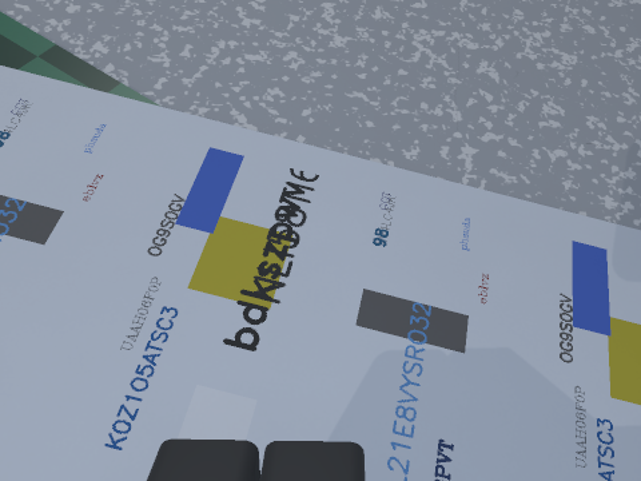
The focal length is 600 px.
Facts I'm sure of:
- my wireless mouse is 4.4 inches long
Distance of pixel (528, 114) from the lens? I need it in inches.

about 6.9 inches

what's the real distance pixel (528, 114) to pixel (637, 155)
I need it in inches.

about 1.3 inches

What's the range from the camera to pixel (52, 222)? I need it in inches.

about 5.4 inches

